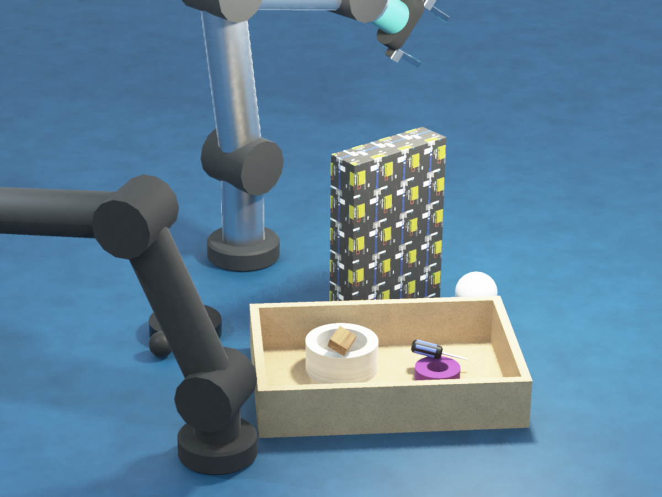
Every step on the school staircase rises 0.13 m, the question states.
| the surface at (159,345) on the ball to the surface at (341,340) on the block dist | 0.28 m |
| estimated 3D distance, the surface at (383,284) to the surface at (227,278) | 0.3 m |
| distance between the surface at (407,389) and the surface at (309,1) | 0.73 m |
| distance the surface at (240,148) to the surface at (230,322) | 0.29 m |
